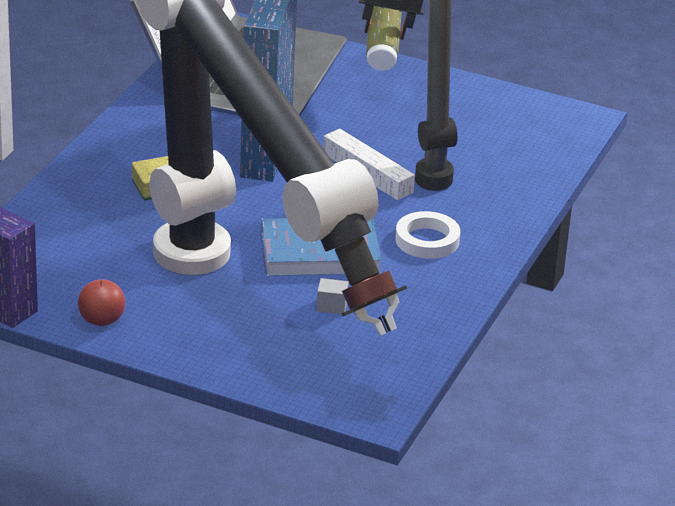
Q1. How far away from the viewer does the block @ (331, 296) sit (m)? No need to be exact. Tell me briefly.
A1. Depth: 4 metres.

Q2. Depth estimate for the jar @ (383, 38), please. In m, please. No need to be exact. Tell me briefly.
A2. Roughly 4.4 metres.

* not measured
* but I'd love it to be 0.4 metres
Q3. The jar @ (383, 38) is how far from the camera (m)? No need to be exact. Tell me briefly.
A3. Maybe 4.4 metres.

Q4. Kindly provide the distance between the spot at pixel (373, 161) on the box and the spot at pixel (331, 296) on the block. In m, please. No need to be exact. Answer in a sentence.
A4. I'd say 0.4 metres.

